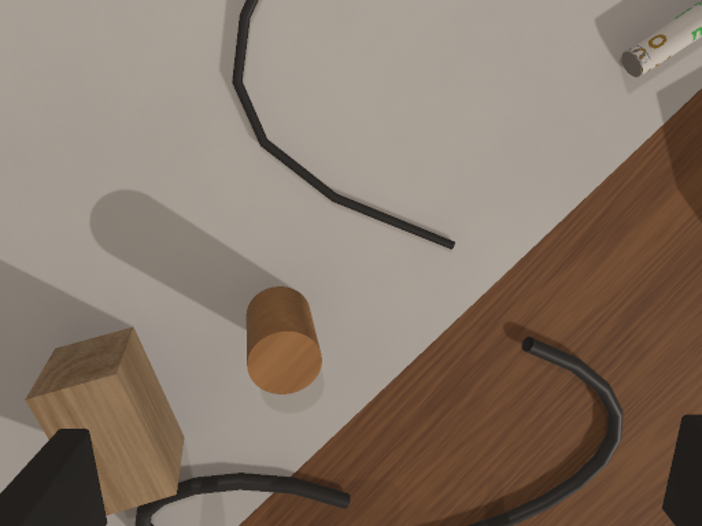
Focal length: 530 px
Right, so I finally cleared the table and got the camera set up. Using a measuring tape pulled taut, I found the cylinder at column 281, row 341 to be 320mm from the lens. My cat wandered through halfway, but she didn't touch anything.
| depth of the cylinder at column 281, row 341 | 320mm |
